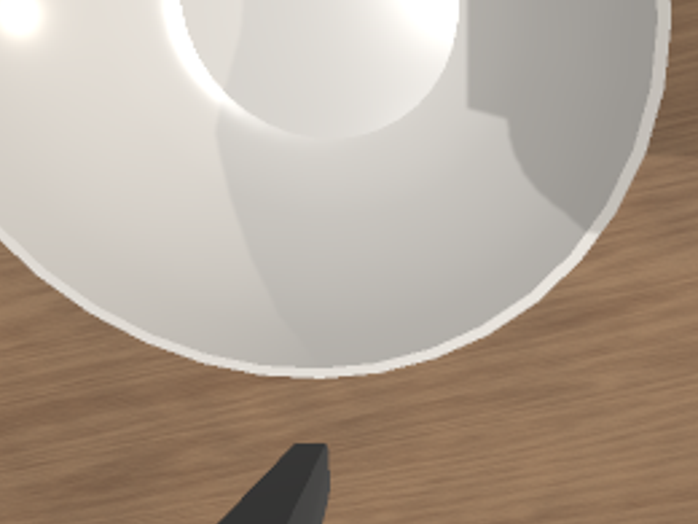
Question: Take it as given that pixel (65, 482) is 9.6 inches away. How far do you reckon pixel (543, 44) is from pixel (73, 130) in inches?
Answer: 3.6 inches

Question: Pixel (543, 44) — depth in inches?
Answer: 6.2 inches

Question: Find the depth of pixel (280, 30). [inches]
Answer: 7 inches

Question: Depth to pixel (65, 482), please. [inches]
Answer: 9.6 inches

